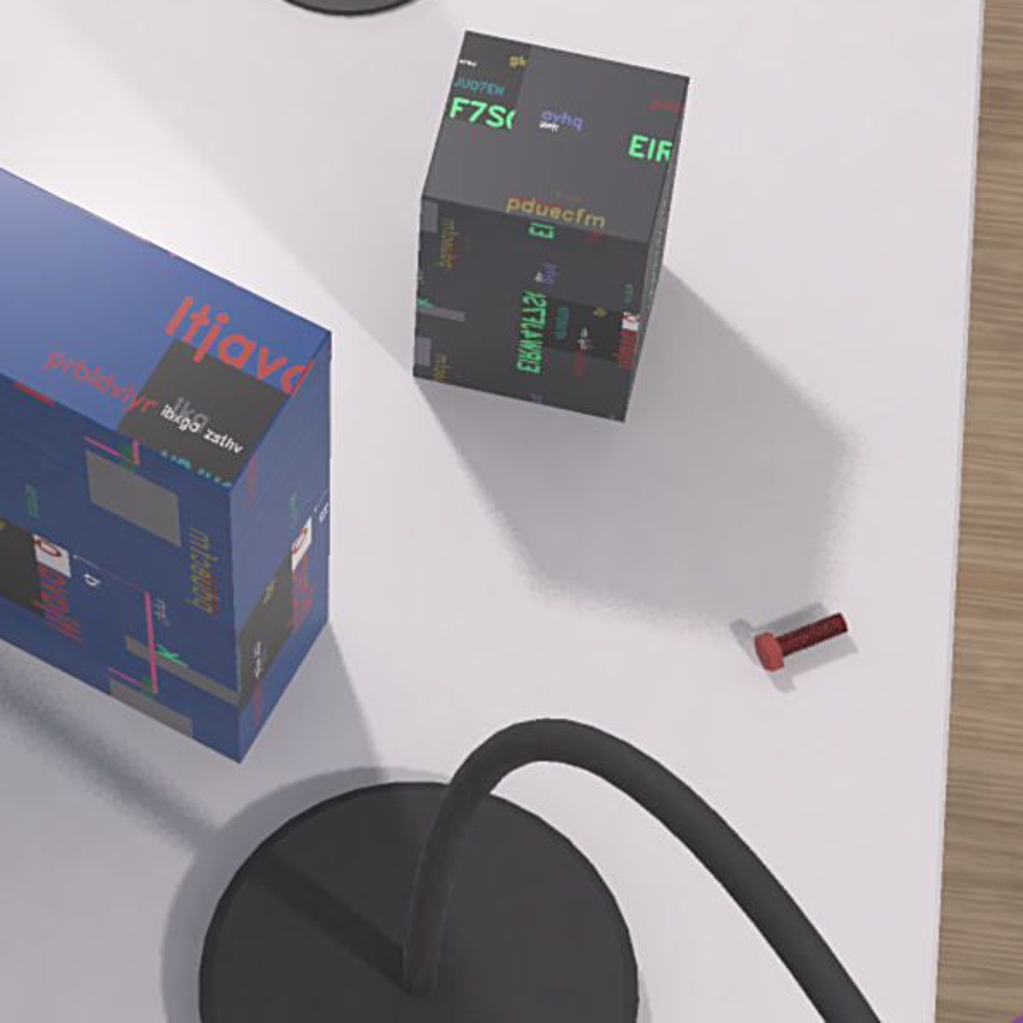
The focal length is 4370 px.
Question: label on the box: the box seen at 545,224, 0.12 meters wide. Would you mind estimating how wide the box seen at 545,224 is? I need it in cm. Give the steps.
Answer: Physical size = 12.0 cm (as stated)
There's nothing to calculate: the width is 12.0 cm.
